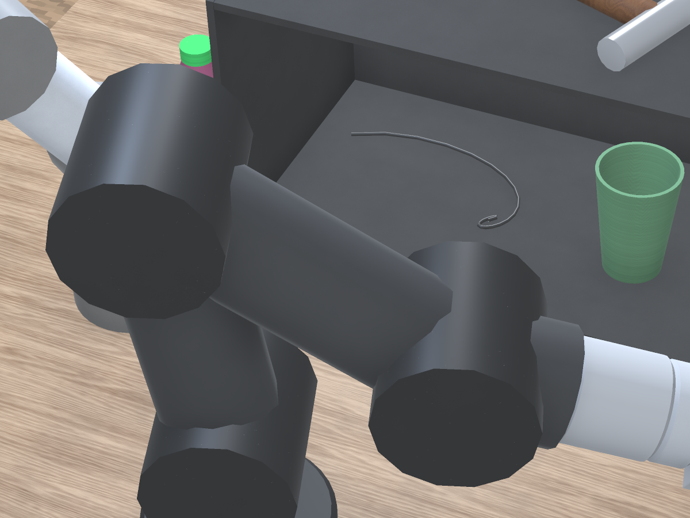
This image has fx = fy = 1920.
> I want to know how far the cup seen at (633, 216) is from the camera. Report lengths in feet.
5 feet
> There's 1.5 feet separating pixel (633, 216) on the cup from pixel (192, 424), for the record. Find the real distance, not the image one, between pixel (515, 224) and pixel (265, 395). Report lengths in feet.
1.5 feet
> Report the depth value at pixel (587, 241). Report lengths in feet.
5.5 feet
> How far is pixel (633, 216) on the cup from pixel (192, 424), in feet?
1.5 feet
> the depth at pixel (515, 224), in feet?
5.5 feet
